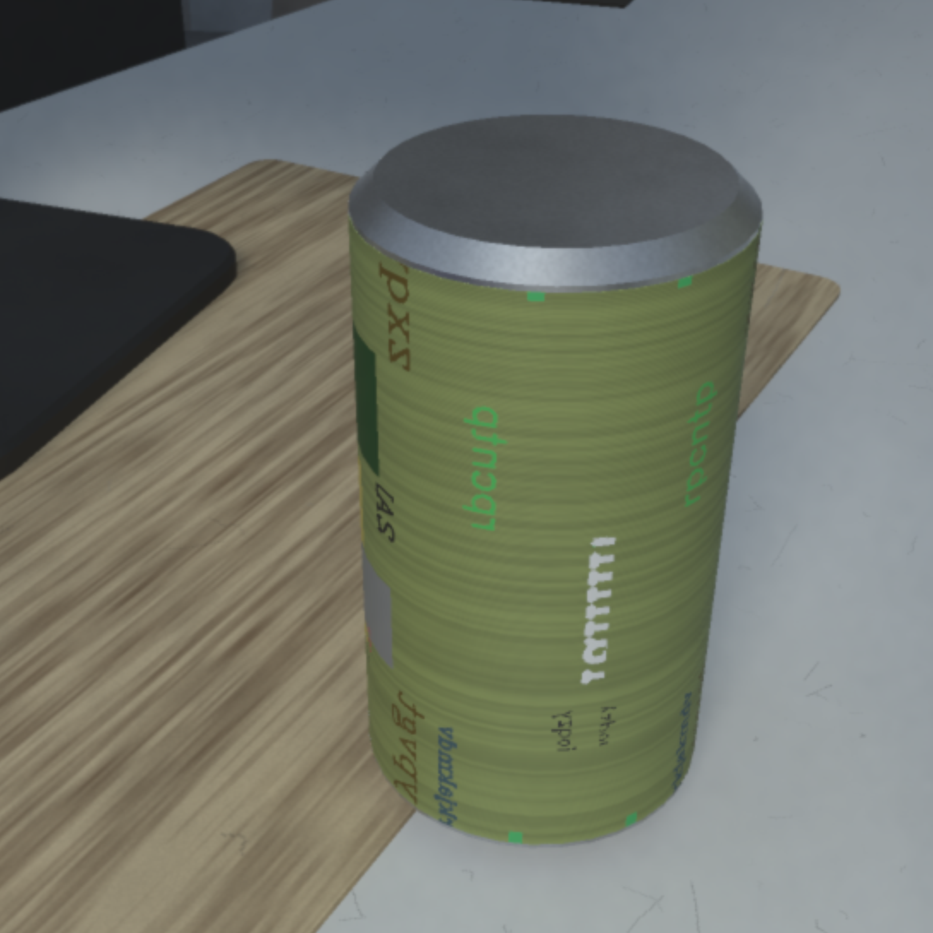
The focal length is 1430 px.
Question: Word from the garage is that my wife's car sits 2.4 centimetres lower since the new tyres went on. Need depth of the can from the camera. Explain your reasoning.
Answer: Real size ≈ 6.2 cm
Edge pixels: (360, 481), (728, 481)
Apparent size = 728 − 360 = 368 px
Depth = focal length × real size ÷ apparent size = 1430 × 6.2 ÷ 368 = 24.1 cm
